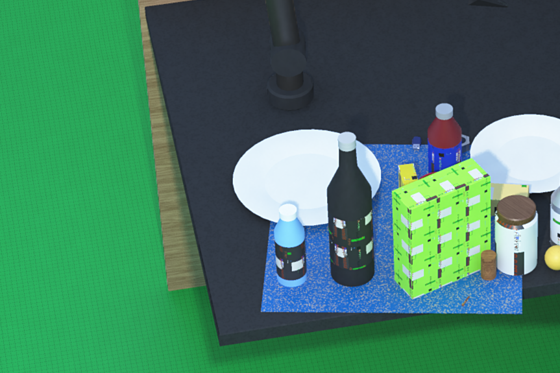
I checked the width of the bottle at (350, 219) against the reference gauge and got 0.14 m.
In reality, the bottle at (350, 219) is 0.14 m wide.
